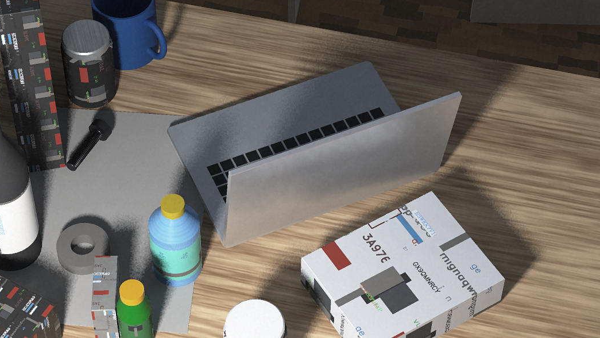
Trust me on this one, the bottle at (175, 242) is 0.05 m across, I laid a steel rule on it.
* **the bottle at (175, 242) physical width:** 0.05 m
